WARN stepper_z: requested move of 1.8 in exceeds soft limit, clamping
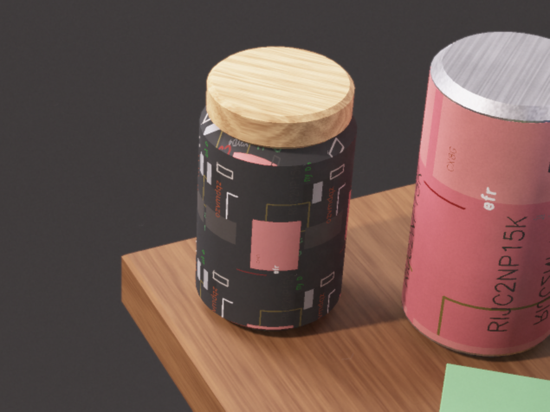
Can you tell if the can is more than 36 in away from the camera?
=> no
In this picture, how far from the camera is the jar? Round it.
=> 23 in
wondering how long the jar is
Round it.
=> 5 in
